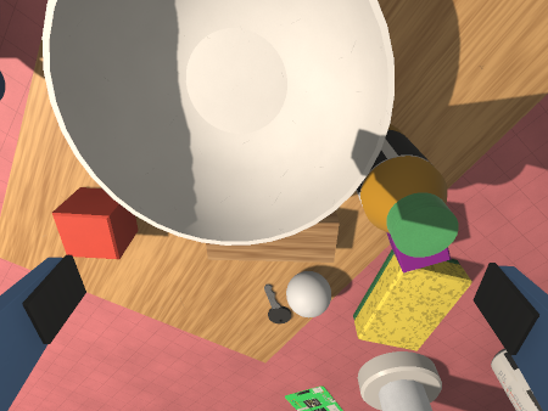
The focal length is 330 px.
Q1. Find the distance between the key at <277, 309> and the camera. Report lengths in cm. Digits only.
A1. 32.7

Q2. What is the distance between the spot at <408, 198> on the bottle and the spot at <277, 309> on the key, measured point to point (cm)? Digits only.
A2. 21

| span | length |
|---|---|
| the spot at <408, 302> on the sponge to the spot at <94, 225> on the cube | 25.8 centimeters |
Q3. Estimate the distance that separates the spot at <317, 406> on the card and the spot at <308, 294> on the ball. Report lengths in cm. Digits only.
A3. 24.4

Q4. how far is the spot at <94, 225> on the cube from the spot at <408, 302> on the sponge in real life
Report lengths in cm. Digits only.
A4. 25.8

